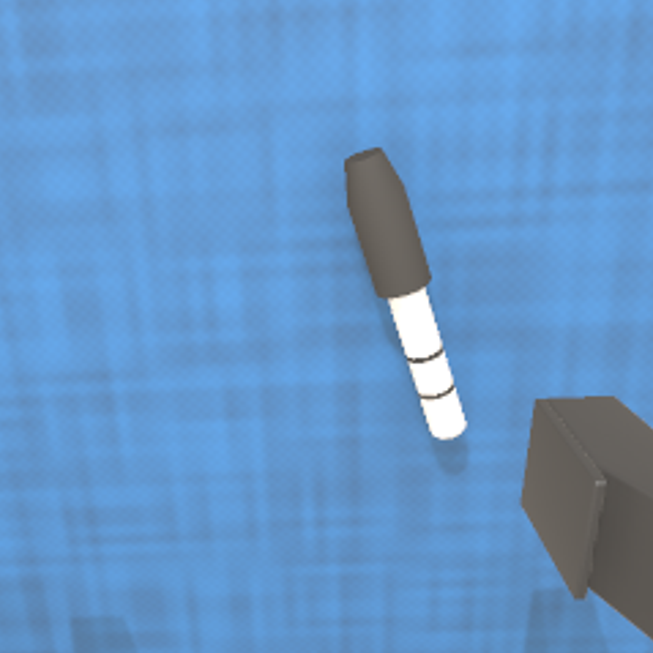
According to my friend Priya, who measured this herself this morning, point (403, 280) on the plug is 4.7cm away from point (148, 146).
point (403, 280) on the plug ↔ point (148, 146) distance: 4.7cm
